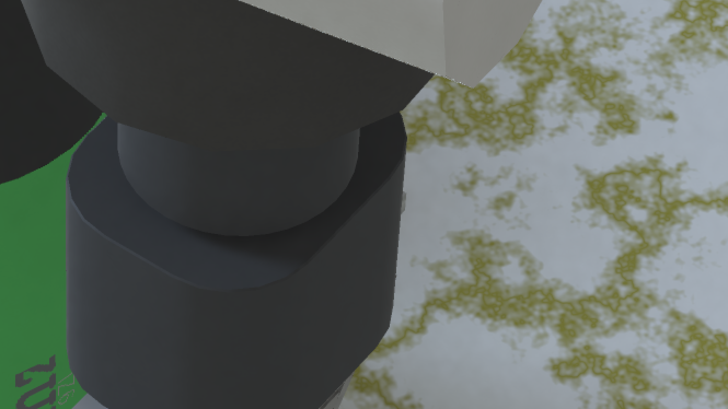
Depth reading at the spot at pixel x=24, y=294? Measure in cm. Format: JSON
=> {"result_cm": 108.5}
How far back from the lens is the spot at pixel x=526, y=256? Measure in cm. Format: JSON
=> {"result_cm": 124.2}
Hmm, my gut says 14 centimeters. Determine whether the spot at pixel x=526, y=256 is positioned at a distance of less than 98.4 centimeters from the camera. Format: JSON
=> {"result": false}
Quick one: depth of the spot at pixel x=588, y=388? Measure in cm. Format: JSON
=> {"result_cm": 121.5}
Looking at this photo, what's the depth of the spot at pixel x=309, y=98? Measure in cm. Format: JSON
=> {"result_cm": 75.7}
